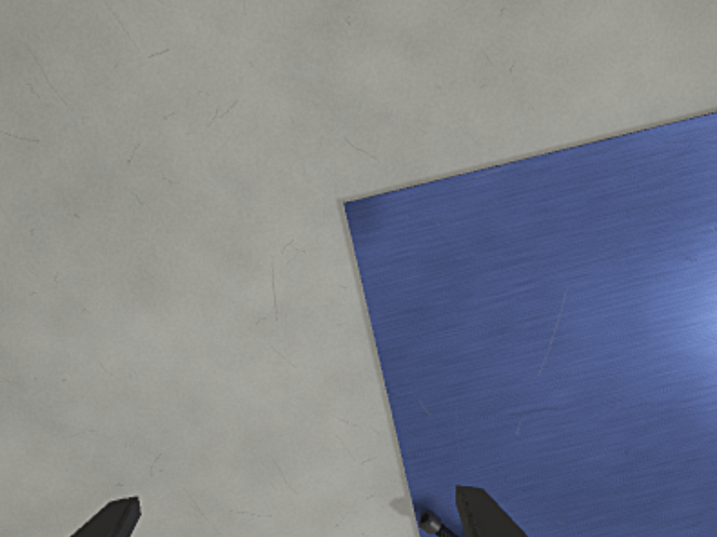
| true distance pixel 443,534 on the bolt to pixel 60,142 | 7.4 inches |
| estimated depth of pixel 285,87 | 6.7 inches |
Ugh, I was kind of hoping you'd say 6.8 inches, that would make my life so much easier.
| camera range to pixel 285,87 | 6.7 inches |
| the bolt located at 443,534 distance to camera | 8.6 inches |
